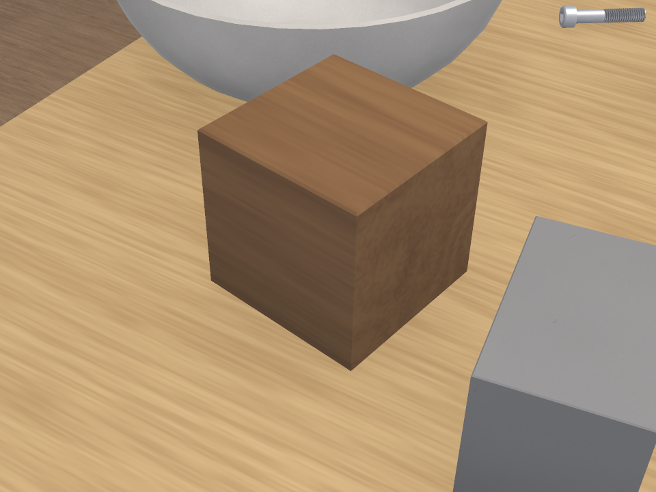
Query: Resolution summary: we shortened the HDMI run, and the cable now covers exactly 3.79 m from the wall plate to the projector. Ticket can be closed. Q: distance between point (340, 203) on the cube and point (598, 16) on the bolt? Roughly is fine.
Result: ~0.23 m
